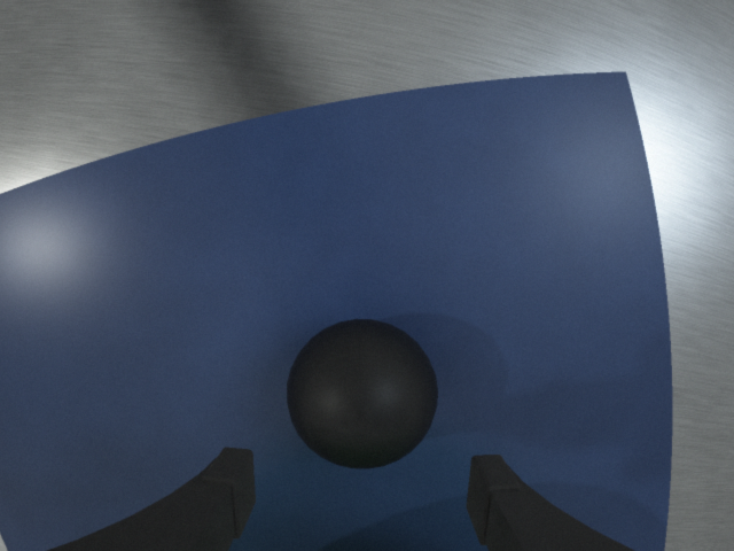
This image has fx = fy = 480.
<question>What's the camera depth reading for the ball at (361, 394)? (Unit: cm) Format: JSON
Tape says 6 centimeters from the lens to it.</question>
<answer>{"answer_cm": 6}</answer>
